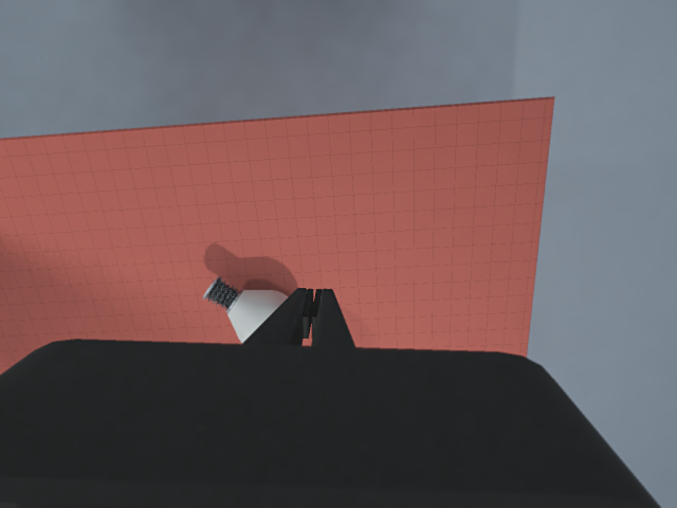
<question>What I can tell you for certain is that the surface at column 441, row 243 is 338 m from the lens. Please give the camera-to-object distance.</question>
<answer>I think there's been a mix-up: it looks like 338 mm, not 338 m.</answer>
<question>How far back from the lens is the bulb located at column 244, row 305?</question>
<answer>Somewhere near 315 mm.</answer>
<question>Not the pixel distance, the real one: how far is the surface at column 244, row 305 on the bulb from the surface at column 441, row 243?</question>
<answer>My estimate is 186 mm.</answer>
